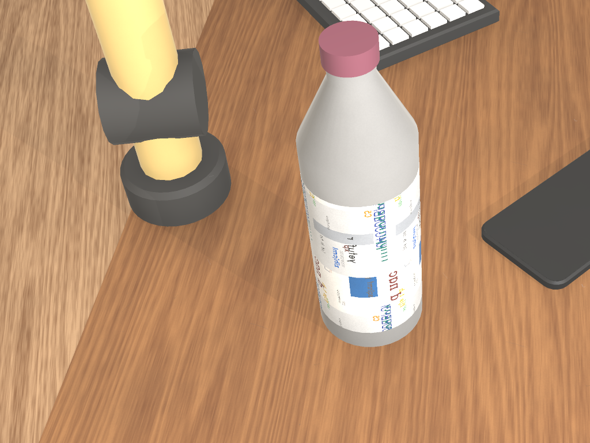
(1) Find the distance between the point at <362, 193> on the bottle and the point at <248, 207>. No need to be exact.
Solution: Roughly 8 inches
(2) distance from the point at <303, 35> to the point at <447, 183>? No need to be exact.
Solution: Roughly 9 inches
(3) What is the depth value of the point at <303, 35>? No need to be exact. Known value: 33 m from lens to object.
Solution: It looks closer to 33 inches, so I'd double-check that 33 m.
